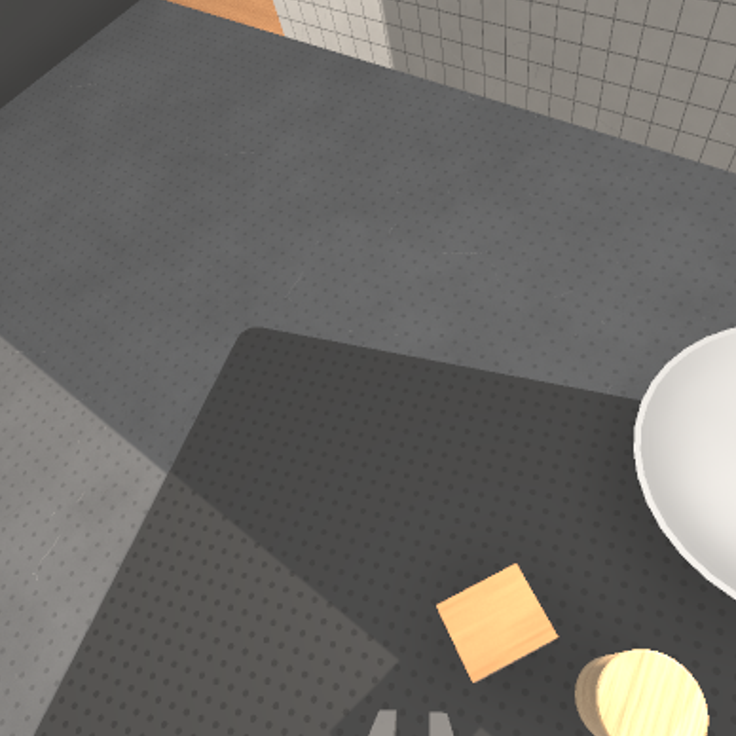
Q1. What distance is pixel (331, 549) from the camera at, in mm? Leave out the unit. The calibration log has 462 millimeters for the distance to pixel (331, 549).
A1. 462

